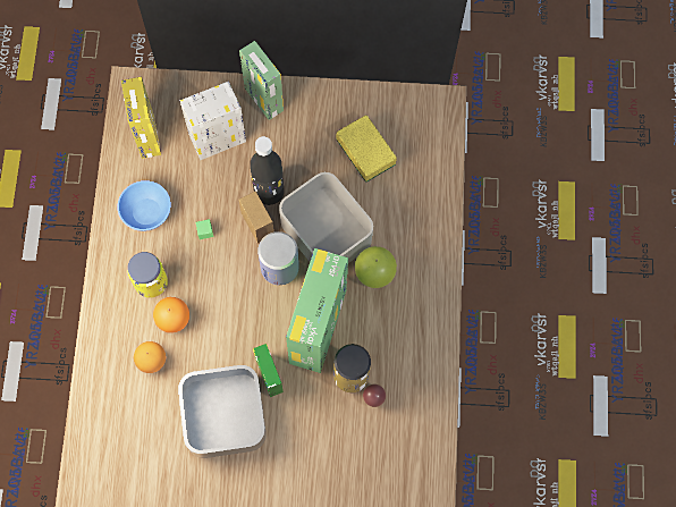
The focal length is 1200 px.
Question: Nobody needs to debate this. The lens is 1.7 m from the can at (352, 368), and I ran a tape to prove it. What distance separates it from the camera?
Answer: 1.7 m

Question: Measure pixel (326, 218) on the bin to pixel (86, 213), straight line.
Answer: 0.8 m

